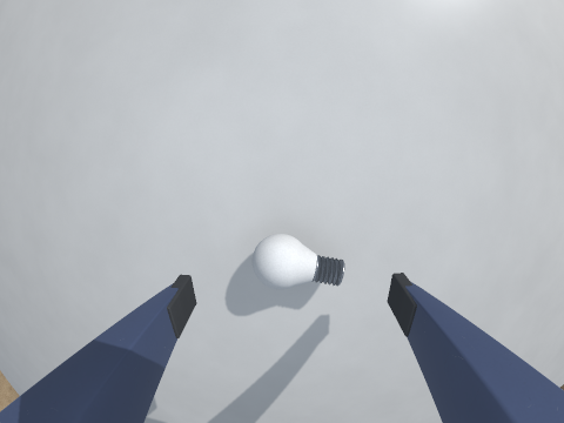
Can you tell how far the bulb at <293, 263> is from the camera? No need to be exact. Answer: It's roughly 11 centimeters from the lens.
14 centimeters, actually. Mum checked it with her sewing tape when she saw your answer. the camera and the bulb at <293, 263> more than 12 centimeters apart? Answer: yes
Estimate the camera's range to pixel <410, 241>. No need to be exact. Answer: The depth is 17 centimeters.
